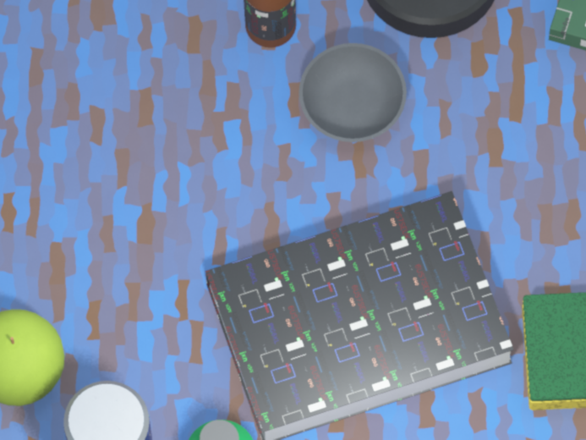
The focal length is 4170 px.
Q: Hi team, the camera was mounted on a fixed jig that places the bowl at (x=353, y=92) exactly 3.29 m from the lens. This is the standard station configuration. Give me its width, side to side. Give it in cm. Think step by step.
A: Depth = 329.0 cm, as given
Endpoints: (316, 56), (388, 128)
Size in pixels = √((388 - 316)² + (128 - 56)²) = 102 px
True size = depth · size in pixels / focal length = 329.0 · 102 / 4170 = 8.0 cm
